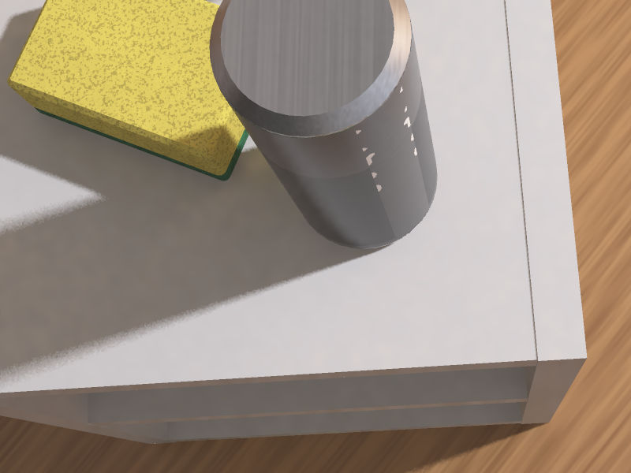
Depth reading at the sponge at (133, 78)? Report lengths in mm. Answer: ~401 mm
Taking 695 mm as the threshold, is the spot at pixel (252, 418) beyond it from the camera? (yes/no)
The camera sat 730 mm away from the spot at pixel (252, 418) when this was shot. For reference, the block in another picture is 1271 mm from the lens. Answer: Yes
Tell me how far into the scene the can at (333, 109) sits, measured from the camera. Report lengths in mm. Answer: ~297 mm
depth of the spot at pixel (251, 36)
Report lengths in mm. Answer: ~306 mm
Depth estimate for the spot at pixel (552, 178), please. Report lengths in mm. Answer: ~430 mm
